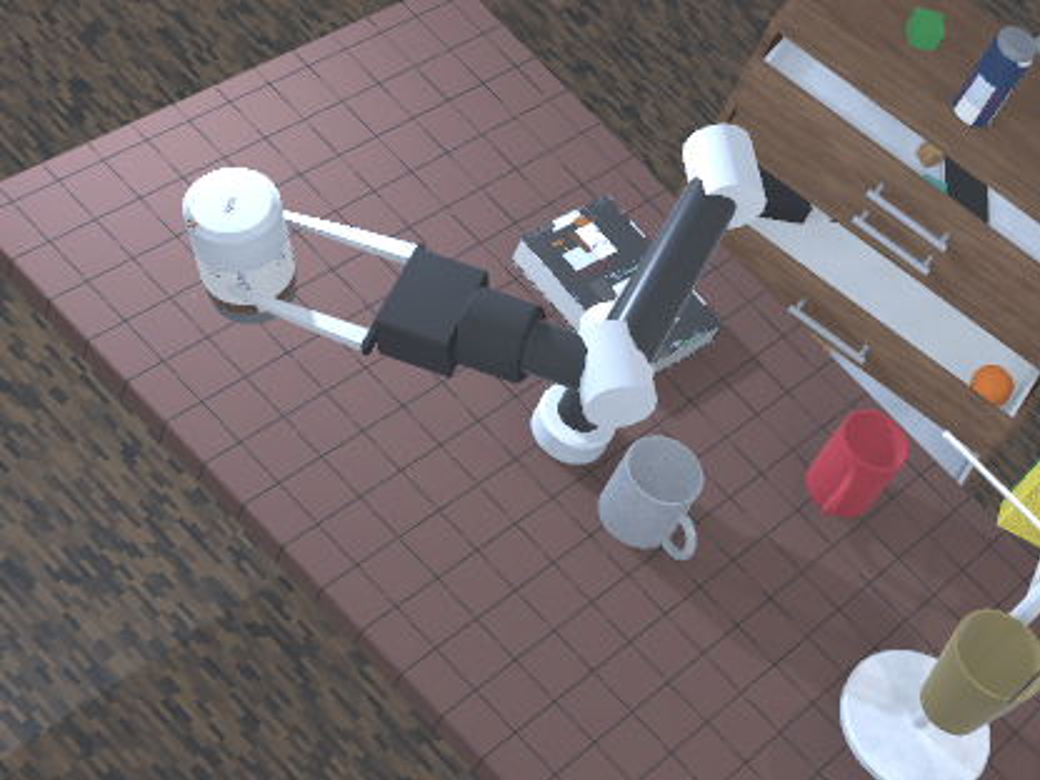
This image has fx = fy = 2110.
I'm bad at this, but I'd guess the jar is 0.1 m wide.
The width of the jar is 0.07 m.
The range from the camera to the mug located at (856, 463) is 2.06 m.
